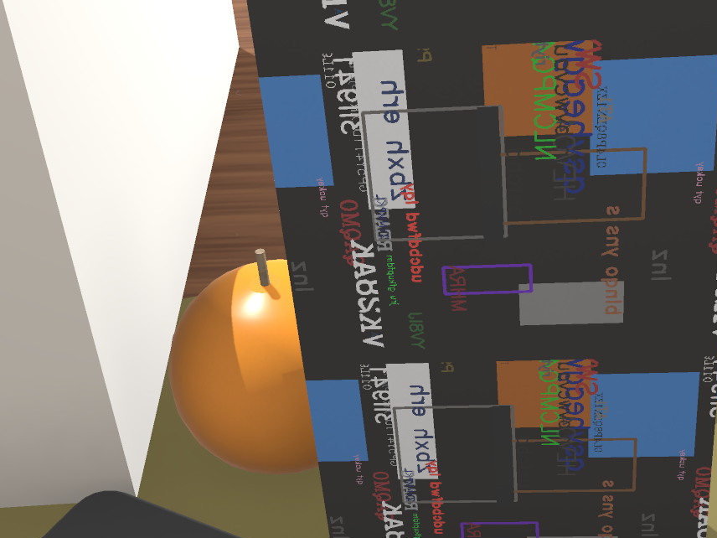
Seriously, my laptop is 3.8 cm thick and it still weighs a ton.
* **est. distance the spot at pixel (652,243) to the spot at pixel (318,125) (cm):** 7
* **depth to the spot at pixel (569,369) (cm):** 26
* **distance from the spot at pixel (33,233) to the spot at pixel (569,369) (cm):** 13
